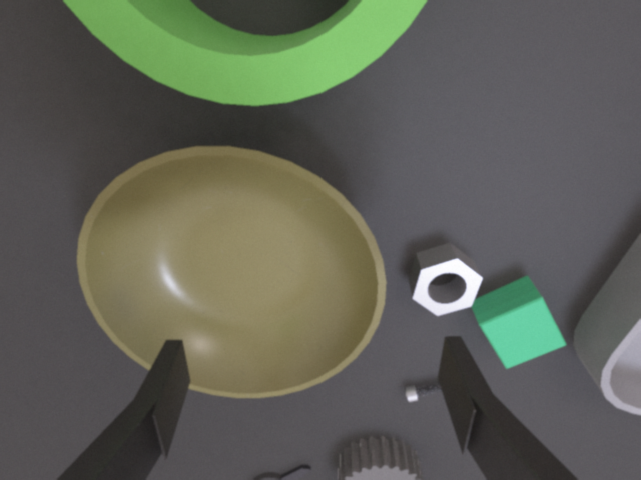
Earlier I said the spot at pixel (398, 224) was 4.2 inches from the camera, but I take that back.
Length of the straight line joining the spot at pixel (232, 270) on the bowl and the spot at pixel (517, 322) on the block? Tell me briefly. I'd say 4.9 inches.
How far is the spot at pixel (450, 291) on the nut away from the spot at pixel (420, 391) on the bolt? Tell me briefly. The distance is about 2.6 inches.
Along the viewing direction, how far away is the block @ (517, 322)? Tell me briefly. It's about 7.5 inches away.
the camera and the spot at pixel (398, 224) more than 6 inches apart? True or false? true
